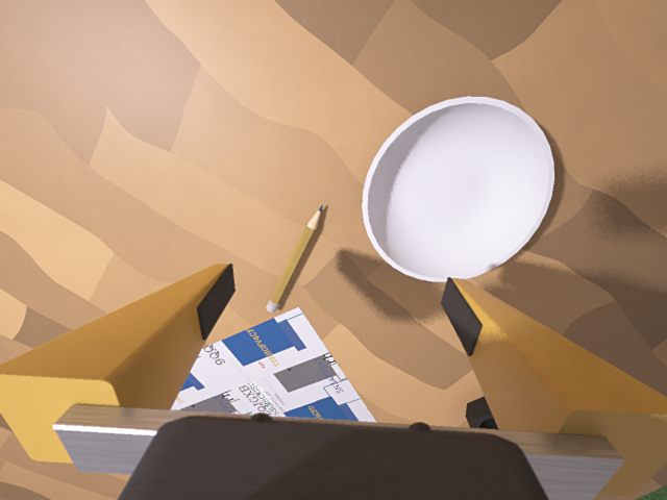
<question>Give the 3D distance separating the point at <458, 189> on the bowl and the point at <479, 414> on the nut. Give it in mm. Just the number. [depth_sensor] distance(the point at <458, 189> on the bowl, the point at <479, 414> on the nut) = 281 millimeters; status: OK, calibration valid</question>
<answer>281</answer>
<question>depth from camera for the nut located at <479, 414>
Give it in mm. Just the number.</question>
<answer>352</answer>
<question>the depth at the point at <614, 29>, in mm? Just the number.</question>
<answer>208</answer>
